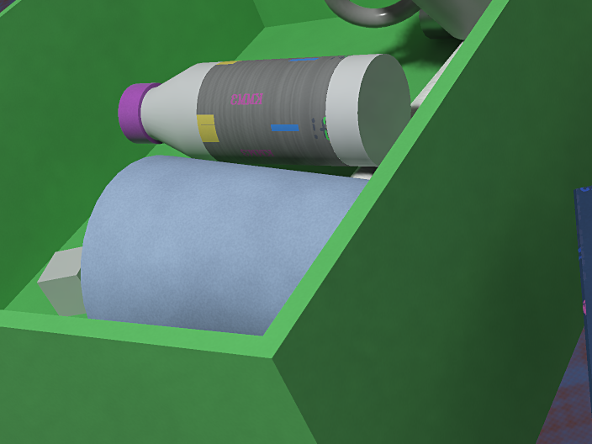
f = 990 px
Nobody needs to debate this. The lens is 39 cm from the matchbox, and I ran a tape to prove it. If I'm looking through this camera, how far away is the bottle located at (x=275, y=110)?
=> 42 cm.
